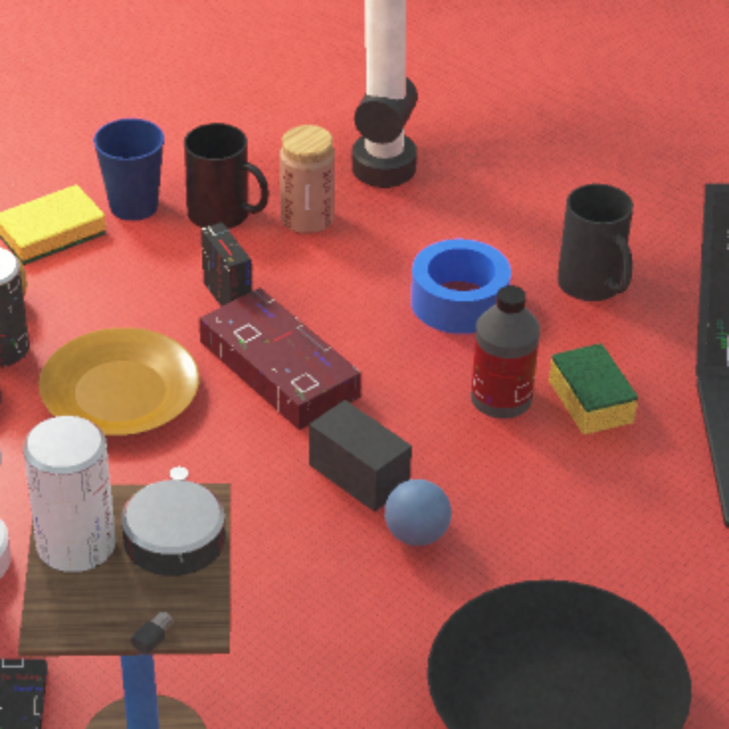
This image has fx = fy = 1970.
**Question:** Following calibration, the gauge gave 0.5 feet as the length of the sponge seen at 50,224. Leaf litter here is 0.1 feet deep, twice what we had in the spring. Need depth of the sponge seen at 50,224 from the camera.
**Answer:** around 9.9 feet

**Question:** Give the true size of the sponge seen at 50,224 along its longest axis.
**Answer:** 0.5 feet

